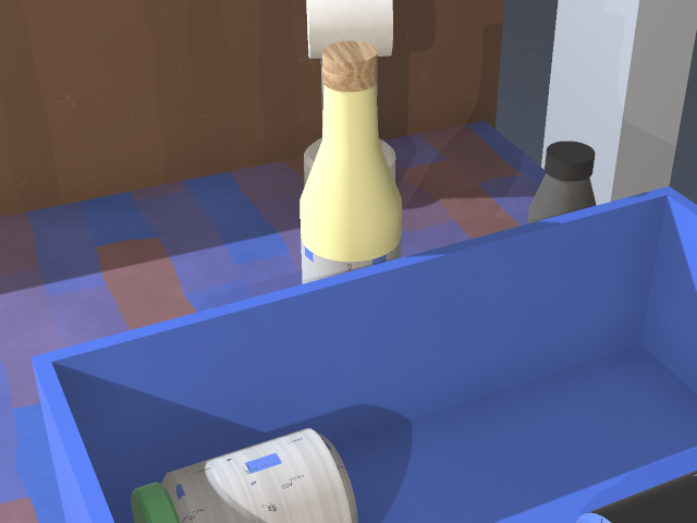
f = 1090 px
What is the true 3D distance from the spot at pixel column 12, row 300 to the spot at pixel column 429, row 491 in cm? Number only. 35.4
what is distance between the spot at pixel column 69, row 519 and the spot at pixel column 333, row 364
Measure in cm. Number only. 16.7
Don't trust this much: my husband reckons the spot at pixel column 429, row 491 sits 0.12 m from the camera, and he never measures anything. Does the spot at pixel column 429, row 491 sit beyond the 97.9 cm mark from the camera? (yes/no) No.
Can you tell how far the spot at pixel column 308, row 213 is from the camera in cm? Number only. 62.3
